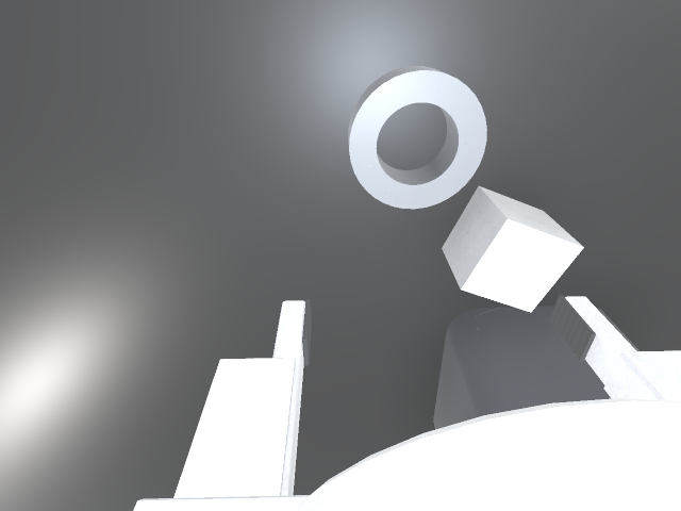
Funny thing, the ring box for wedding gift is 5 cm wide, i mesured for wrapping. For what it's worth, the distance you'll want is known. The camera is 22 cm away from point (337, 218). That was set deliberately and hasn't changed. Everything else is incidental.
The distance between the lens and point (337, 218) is 22 cm.
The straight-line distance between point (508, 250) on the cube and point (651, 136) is 10 cm.
